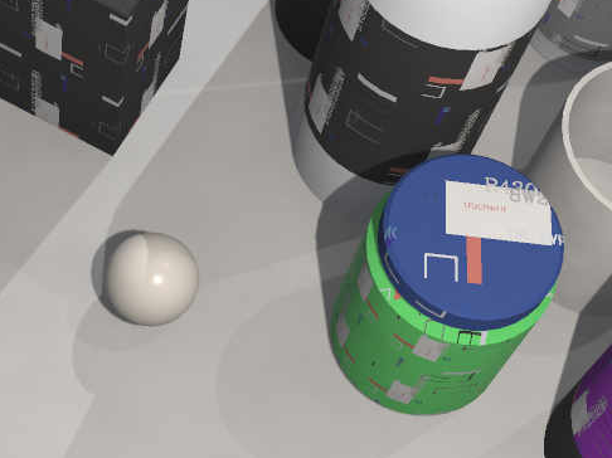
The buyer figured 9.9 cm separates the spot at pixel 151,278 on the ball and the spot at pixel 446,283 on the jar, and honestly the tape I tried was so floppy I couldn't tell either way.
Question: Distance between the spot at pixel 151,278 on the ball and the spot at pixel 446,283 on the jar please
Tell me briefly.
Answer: ~13.7 cm

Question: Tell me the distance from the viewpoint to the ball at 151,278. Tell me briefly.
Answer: Depth: 64 cm.

